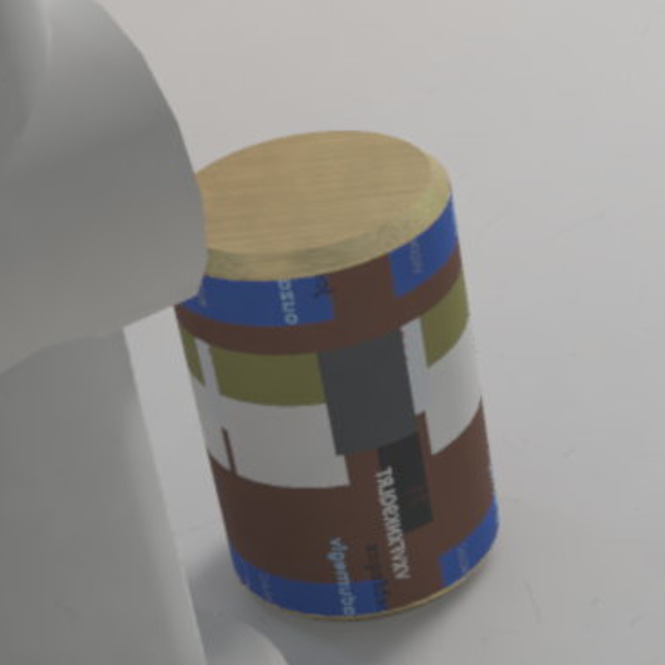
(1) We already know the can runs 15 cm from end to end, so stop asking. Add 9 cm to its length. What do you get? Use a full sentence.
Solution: Going by the figure you gave, it's 24 cm.
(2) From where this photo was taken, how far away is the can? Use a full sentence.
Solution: The camera depth at the can is 59.6 cm.
